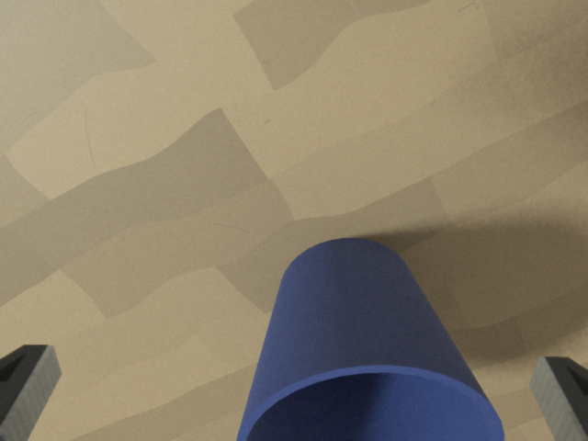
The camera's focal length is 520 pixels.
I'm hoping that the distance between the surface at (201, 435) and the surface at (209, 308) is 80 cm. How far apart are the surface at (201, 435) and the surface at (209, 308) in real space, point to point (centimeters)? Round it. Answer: roughly 9 cm
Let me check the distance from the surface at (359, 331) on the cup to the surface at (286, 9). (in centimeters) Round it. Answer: About 11 cm.
